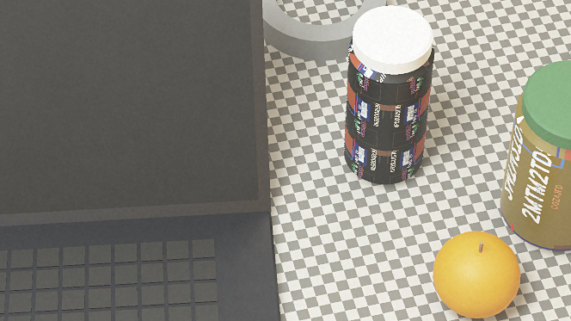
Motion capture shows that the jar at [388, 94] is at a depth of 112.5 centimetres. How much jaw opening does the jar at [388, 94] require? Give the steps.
Depth = 112.5 cm (given)
Edge pixels: (347, 92), (429, 97)
Span in pixels = √((429 - 347)² + (97 - 92)²) = 82 px
Focal length ≈ 1550 px
Actual span = depth × span in pixels / focal length = 112.5 × 82 / 1550 = 6.0 cm
